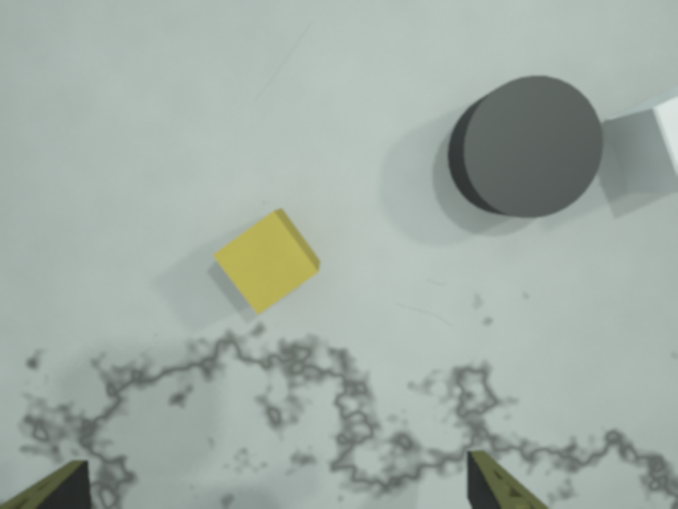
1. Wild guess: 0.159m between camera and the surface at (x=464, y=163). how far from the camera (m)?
0.131m.
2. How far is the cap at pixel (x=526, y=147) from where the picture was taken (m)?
0.13m.
